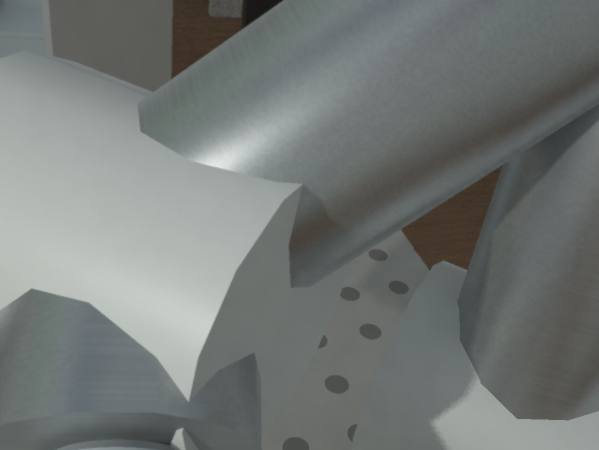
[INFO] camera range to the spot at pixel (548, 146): 24 cm
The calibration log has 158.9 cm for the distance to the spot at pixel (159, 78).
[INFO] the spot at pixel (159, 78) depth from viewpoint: 158.9 cm
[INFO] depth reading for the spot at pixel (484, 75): 18.5 cm
